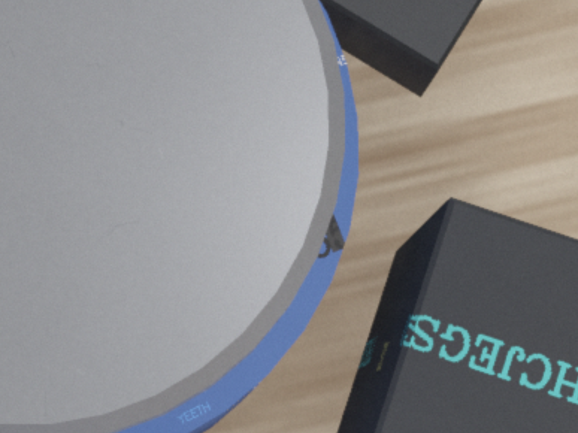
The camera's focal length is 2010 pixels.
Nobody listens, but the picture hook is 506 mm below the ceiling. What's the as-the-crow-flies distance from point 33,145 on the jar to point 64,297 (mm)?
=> 17 mm
